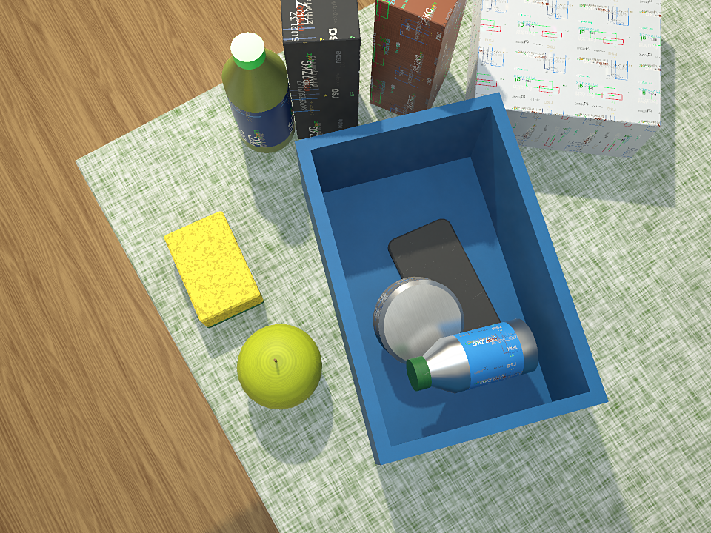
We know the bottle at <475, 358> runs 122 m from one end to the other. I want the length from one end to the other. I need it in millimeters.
122 m can't be right. It looks like about 122 mm.

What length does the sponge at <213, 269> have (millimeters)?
104 mm.

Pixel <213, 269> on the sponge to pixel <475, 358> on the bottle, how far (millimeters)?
272 mm.

